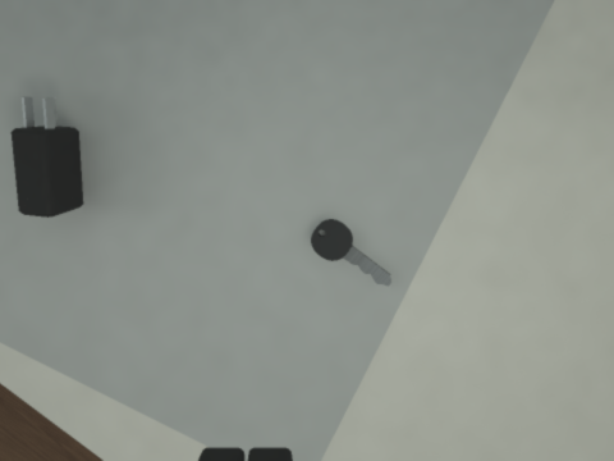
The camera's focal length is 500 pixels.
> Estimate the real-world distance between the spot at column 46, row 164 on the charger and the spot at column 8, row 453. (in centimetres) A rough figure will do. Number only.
136
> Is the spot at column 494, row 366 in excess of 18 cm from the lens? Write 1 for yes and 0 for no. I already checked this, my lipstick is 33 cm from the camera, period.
1
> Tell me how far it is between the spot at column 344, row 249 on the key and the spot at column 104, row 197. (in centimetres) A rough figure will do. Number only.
15
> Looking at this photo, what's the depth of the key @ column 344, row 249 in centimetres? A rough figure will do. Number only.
28
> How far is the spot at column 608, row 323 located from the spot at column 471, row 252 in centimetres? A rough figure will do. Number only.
8
